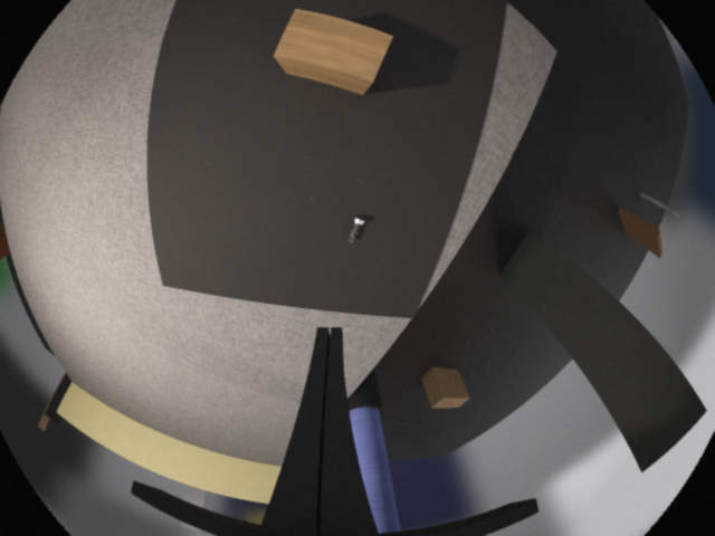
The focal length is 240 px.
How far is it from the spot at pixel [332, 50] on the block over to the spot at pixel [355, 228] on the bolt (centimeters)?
17.5 centimeters

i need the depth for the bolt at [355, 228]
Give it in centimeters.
25.7 centimeters

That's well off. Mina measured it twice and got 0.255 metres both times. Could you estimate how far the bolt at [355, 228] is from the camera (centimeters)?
25.5 centimeters

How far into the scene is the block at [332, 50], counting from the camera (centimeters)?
12.5 centimeters

